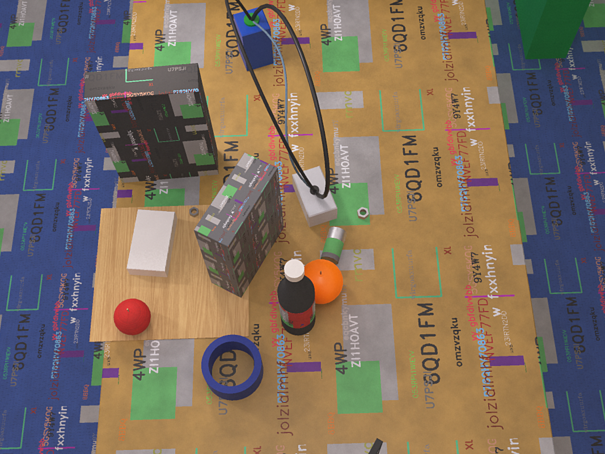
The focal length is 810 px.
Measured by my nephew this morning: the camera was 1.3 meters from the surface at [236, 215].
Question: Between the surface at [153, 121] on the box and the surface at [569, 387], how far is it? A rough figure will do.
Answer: 1.5 meters.

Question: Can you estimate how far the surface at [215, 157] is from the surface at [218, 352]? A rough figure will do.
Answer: 0.4 meters.

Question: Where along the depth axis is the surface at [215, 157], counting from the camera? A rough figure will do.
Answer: 1.6 meters.

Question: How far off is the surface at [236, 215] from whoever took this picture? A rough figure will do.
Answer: 1.3 meters.

